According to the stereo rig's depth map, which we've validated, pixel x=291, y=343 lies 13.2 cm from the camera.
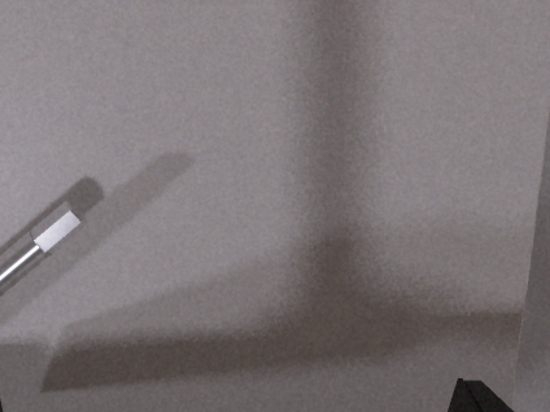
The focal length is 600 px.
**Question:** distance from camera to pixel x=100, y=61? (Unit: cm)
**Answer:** 10.7

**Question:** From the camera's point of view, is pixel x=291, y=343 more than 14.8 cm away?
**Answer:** nope

